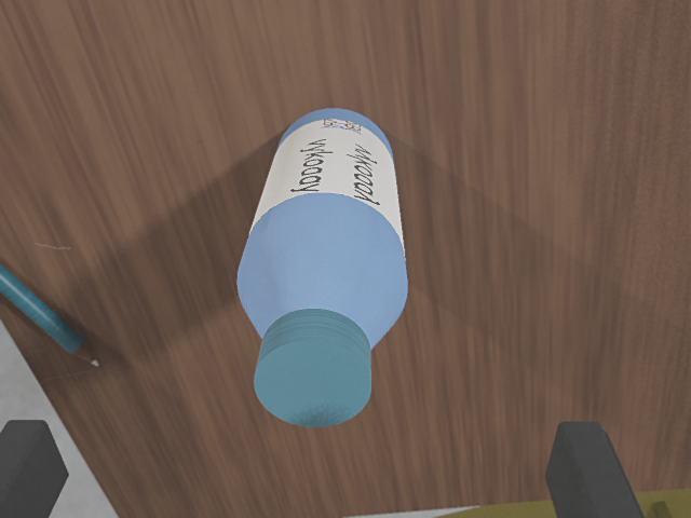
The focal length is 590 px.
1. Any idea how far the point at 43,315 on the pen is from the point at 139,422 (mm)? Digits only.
94
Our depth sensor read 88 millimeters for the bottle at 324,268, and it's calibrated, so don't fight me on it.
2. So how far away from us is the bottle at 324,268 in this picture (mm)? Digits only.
88
